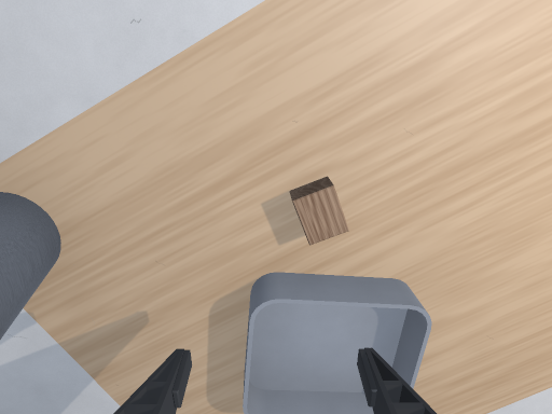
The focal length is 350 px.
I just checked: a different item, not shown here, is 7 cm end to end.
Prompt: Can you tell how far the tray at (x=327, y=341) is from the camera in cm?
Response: That's 26 cm.

